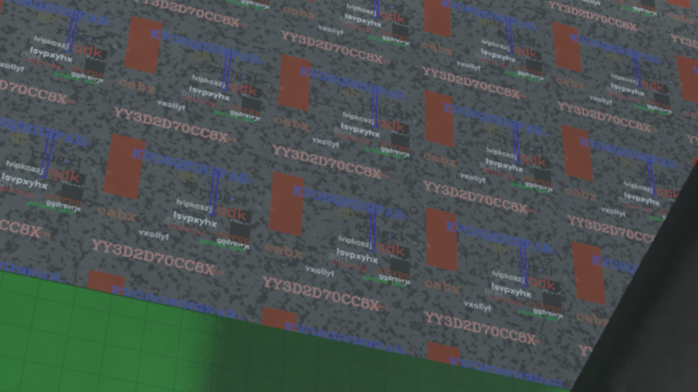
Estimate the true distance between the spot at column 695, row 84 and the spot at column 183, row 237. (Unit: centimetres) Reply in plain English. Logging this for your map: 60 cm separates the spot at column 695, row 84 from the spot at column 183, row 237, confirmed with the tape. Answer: The 3D distance between the spot at column 695, row 84 and the spot at column 183, row 237 comes to 60 cm.
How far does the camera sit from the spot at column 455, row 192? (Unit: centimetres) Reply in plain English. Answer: The z-distance from the camera to the spot at column 455, row 192 is 130 cm.
